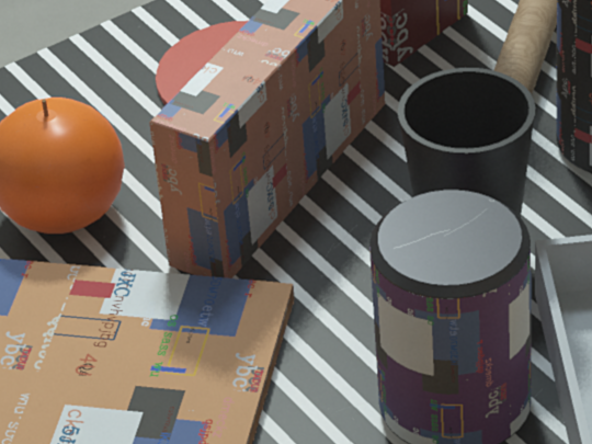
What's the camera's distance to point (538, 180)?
51.4 inches.
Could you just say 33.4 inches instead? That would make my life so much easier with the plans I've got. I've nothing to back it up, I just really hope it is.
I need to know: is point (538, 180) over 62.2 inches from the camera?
No.
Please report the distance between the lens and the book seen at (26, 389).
46.9 inches.
